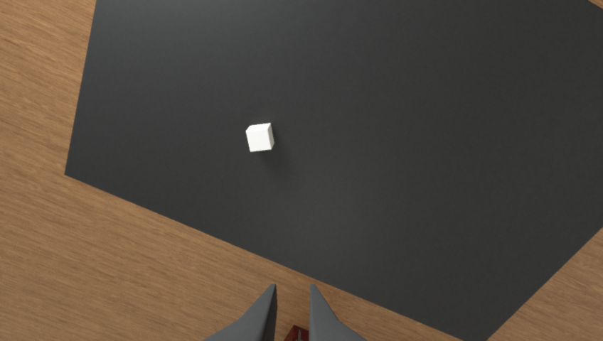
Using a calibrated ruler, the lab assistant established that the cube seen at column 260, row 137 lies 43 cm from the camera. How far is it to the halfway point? 21.5 cm
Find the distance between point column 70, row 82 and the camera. roughly 123.2 cm
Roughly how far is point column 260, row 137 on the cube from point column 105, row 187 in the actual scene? roughly 27.4 cm
